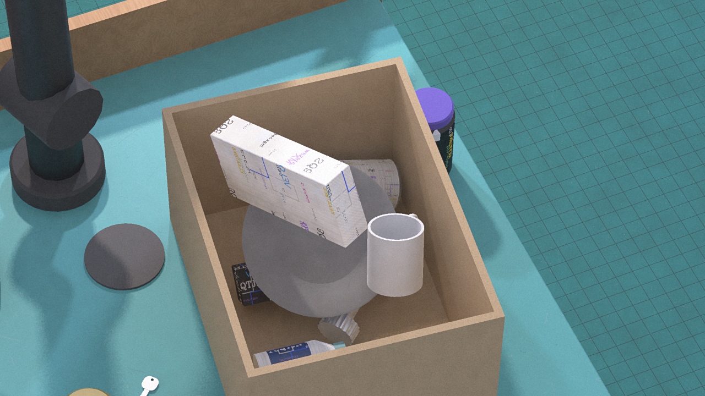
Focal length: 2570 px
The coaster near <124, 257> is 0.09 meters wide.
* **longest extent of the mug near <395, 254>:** 0.09 meters
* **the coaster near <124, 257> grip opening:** 0.09 meters
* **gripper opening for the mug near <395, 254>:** 0.06 meters
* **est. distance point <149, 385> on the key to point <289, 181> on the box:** 0.3 meters
